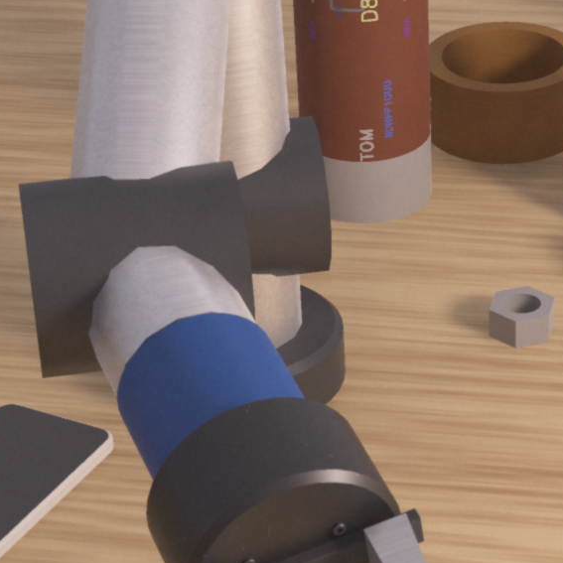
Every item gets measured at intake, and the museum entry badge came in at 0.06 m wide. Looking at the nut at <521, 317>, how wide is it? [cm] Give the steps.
Distance from the camera ≈ 131.0 cm
Edges: (490, 317), (553, 317)
Size in the image = 553 - 490 = 63 px
Focal length ≈ 2480 px
Physical size = distance from the camera × size in the image / focal length = 131.0 × 63 / 2480 = 3.3 cm
